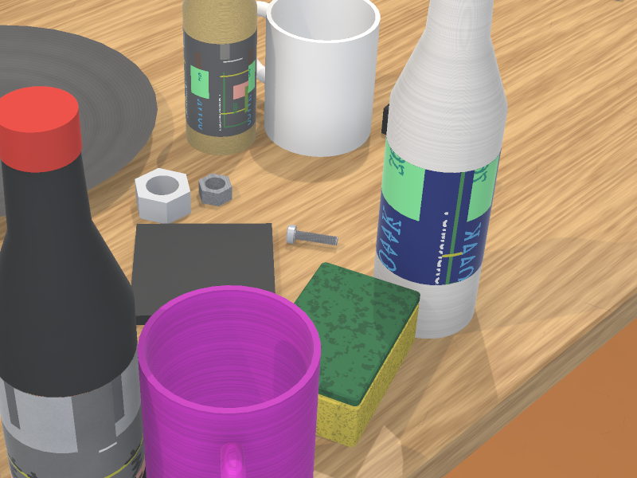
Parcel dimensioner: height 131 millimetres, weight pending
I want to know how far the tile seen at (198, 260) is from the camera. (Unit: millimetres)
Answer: 720
